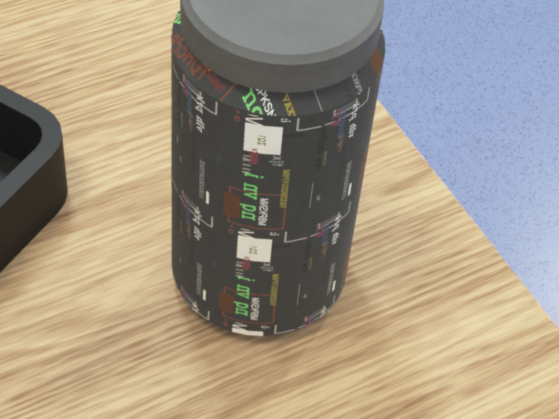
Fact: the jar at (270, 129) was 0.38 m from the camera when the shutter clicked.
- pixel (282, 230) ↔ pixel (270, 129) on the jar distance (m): 0.05
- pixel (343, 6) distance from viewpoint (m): 0.38
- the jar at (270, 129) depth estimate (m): 0.38
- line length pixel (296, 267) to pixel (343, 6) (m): 0.1
